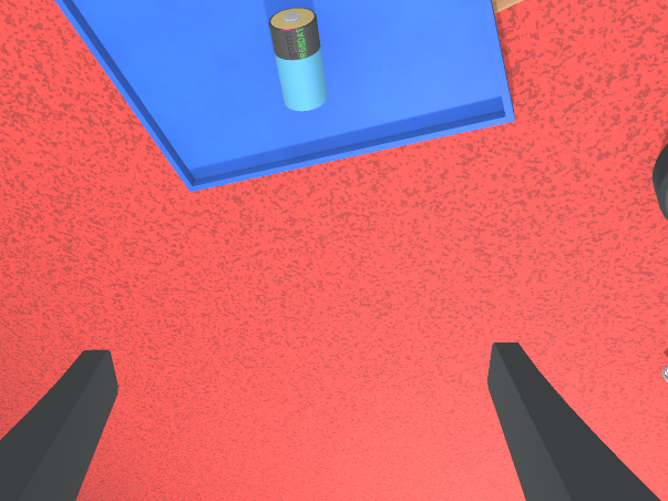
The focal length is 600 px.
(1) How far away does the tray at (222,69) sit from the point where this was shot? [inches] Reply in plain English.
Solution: 14.5 inches or so.
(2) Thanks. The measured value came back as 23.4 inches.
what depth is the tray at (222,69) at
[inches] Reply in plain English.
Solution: 23.4 inches, as you mentioned.
